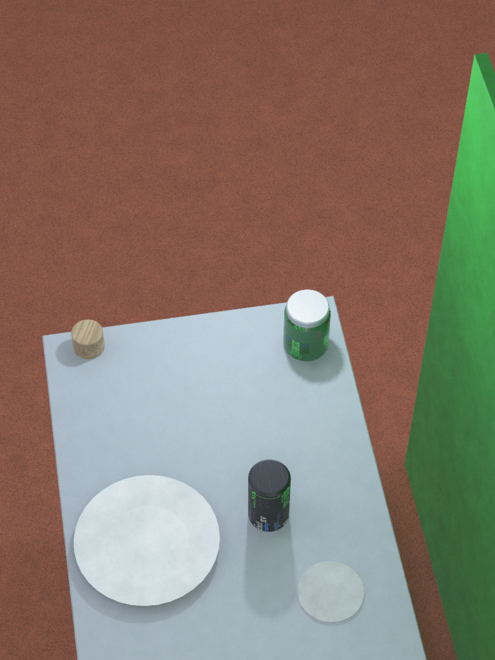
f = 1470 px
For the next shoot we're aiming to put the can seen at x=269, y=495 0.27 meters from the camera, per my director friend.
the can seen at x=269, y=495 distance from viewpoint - 2.25 meters
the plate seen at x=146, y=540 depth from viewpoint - 2.33 meters
